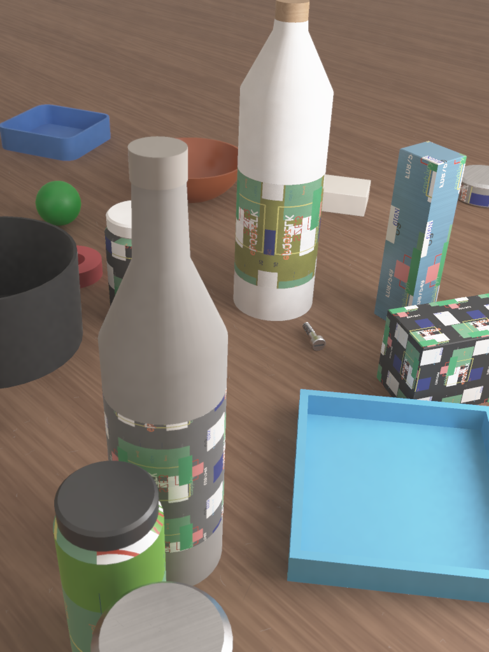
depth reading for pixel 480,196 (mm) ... 1047
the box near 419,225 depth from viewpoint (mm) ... 722
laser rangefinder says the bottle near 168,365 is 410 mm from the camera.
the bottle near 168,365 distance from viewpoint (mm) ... 410
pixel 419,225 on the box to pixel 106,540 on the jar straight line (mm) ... 468
